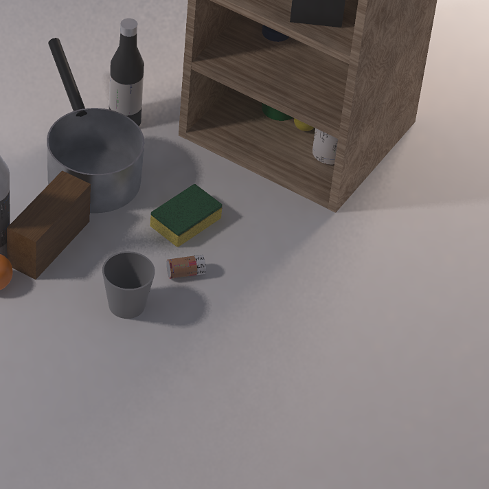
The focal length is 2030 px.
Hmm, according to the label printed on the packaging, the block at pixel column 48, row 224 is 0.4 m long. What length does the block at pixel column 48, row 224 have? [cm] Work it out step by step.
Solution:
True size = 40.0 cm, as given
There's nothing to calculate: the length is 40.0 cm.
